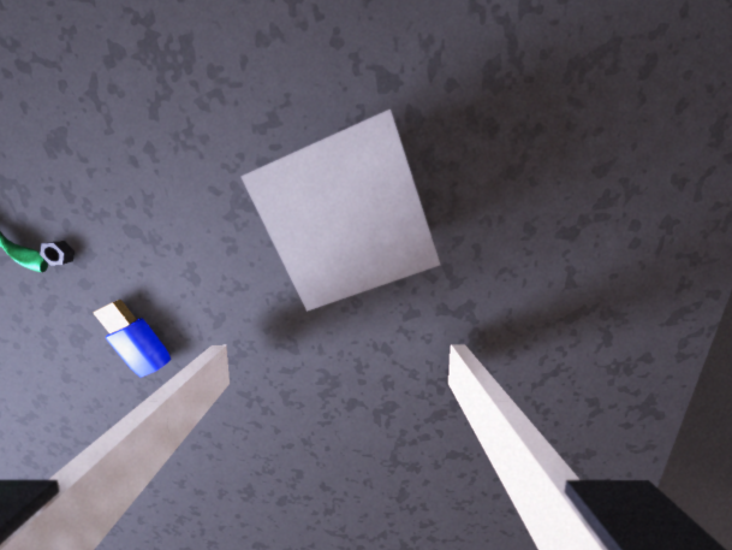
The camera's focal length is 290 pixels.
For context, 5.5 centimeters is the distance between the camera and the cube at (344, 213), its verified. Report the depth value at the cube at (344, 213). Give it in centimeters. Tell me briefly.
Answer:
Depth: 5.5 centimeters.
